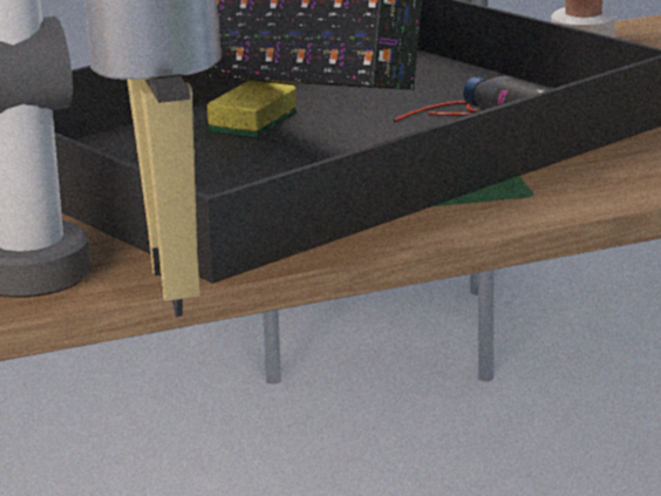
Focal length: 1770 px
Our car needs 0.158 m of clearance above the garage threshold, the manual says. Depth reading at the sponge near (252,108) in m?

Around 1.808 m.

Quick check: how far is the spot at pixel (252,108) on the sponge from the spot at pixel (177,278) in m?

Around 0.829 m.

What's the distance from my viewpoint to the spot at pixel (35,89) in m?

Around 1.411 m.

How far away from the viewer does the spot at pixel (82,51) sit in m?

Around 5.237 m.

